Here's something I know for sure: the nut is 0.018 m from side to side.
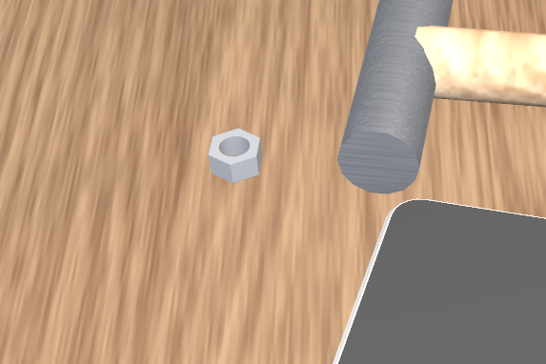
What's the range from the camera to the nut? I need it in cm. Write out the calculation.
Actual size = 1.8 cm (your figure)
Edges: (209, 159), (262, 152)
Size in pixels = sqrt((262 - 209)**2 + (159 - 152)**2) = 53 px
Focal length ~ 1310 px
Distance = focal length * actual size / size in pixels = 1310 * 1.8 / 53 = 44.5 cm
